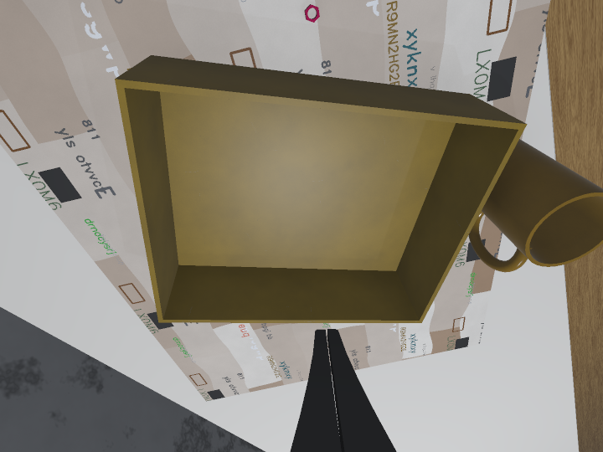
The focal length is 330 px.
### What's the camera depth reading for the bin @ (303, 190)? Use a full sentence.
Measured from the camera, the bin @ (303, 190) is 31.8 cm away.

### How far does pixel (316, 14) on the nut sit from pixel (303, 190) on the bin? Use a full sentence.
The direct distance between pixel (303, 190) on the bin and pixel (316, 14) on the nut works out to 14.3 cm.

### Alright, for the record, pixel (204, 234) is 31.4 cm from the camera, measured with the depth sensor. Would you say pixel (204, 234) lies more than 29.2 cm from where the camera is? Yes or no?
Yes.

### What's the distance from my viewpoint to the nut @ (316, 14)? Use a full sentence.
The distance from the camera to the nut @ (316, 14) is 21.8 cm.

